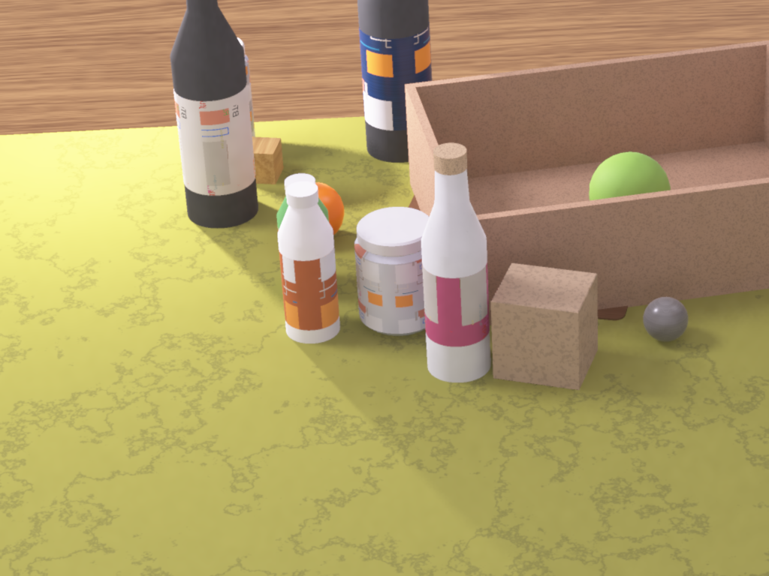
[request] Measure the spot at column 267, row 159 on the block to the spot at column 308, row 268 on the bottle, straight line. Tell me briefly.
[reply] Somewhere around 0.33m.
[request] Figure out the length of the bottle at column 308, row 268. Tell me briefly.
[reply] Around 0.16m long.
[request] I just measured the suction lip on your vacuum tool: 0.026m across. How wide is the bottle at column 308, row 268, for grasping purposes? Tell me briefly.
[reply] Looks like 0.05m.
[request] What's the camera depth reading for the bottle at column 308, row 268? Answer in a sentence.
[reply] The depth is 2.27m.
